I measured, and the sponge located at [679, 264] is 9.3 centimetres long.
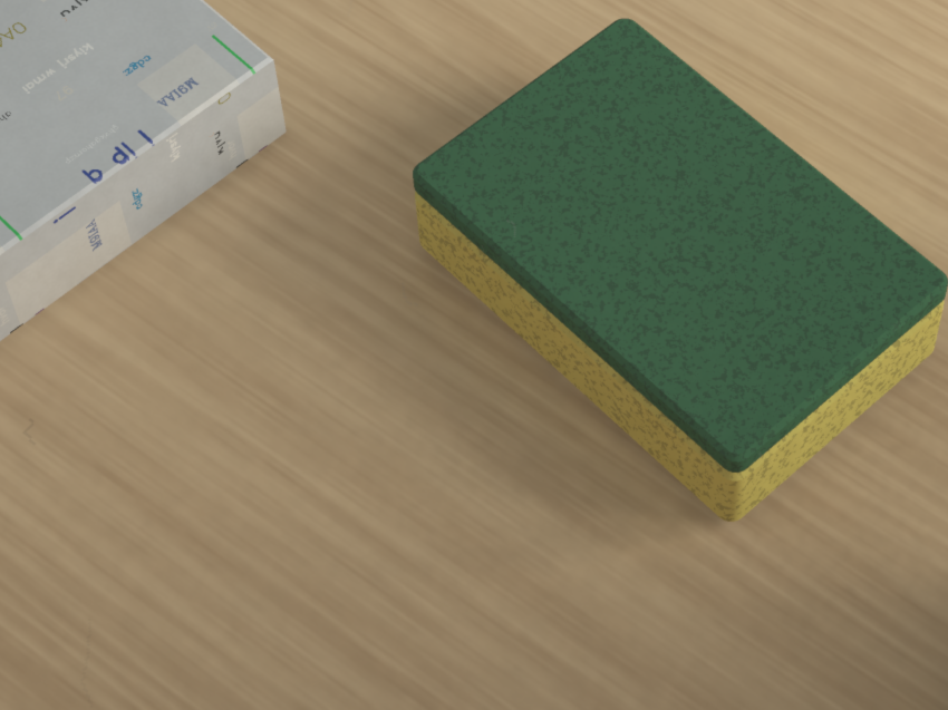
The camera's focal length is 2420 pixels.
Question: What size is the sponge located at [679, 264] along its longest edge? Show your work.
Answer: Physical span = 9.3 cm (from the question)
No estimate is needed, so the answer is 9.3 cm.
